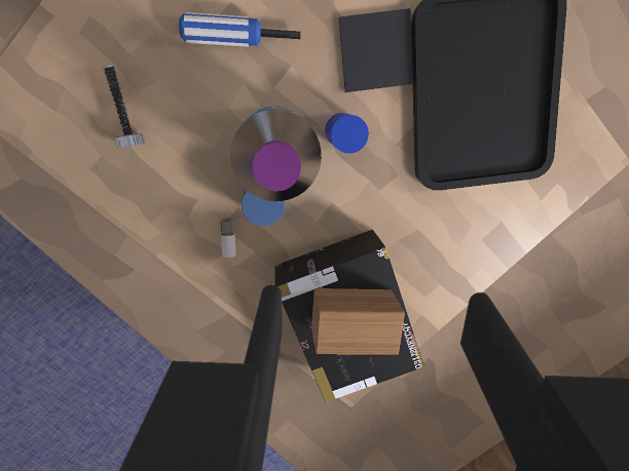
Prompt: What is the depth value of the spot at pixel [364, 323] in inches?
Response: 14.1

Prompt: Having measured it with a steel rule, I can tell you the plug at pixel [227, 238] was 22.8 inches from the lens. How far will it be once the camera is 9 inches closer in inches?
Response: 13.8

